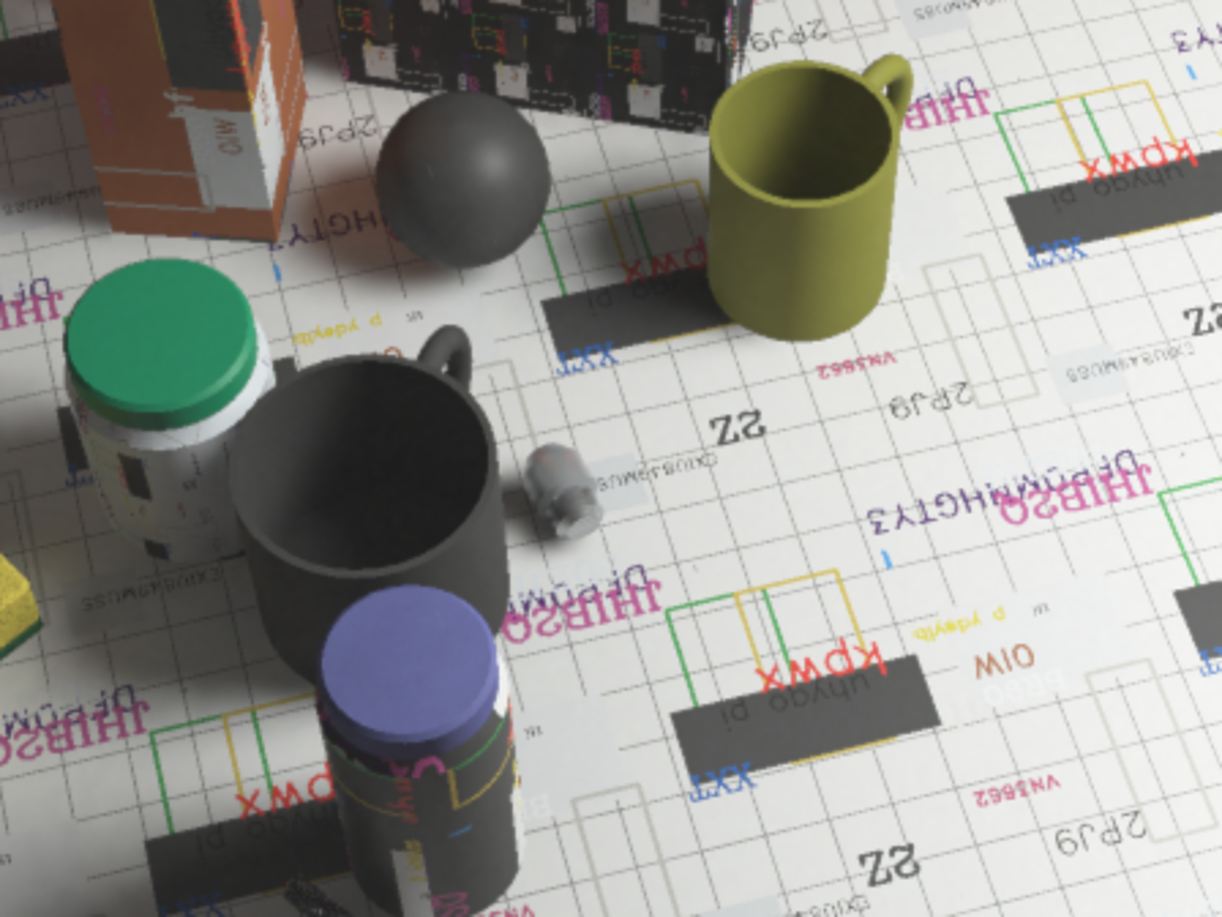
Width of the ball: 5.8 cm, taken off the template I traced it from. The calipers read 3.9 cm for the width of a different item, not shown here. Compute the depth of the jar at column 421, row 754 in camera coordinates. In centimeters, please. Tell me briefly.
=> The jar at column 421, row 754 is at a depth of 77.5 cm.
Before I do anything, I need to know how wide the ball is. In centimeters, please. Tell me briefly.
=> The ball has a width of 5.8 cm.
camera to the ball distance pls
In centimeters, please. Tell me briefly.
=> Relative to the camera, the ball sits at a depth of 94.5 cm.
